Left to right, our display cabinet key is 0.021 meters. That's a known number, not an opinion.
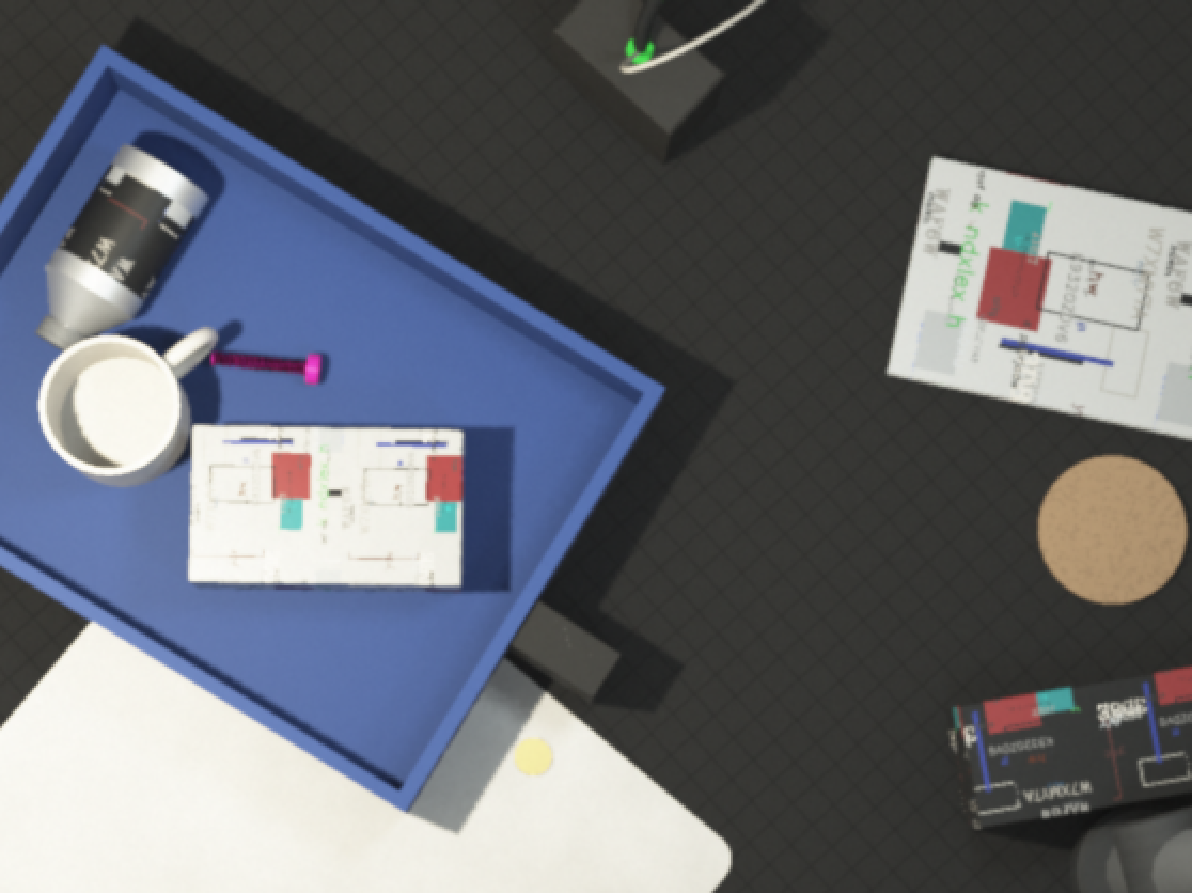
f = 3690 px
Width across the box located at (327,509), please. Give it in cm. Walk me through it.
Distance ≈ 222.4 cm
Endpoints: (325, 588), (328, 428)
Size in the image = √((328 − 325)² + (588 − 428)²) = 160 px
True size = distance × size in the image ÷ focal length = 222.4 × 160 ÷ 3690 = 9.6 cm
